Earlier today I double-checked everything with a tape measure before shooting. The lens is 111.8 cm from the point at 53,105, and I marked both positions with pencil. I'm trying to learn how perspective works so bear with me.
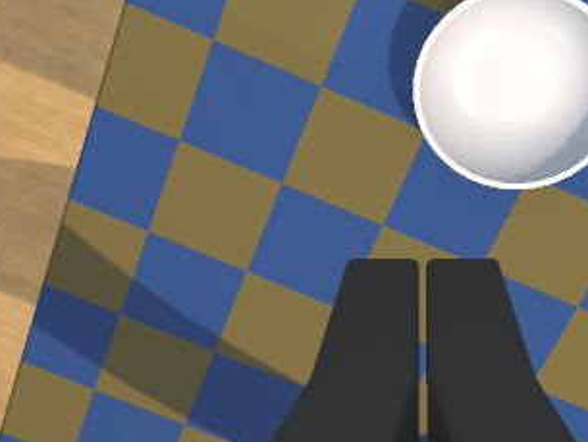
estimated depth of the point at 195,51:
35.9 cm
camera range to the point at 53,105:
111.8 cm
